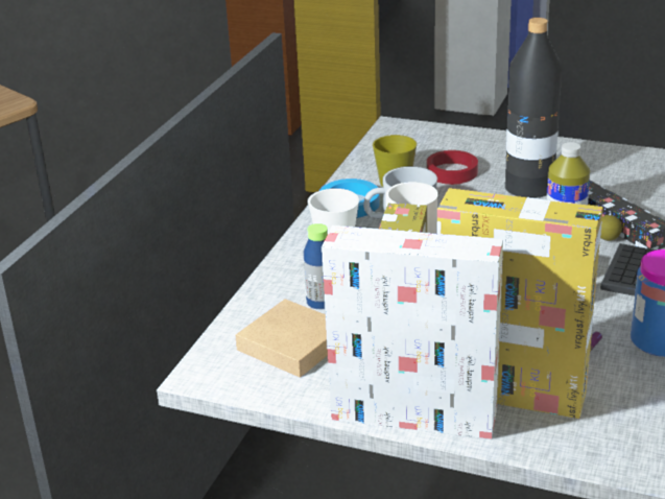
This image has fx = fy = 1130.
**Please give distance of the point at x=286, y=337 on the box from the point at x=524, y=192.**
Around 2 feet.

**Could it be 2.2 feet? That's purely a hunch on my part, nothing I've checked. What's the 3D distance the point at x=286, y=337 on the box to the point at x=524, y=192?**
Around 2 feet.

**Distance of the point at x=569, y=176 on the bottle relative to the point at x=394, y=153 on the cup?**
Around 1.1 feet.

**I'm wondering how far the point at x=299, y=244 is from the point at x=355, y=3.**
Around 4.5 feet.

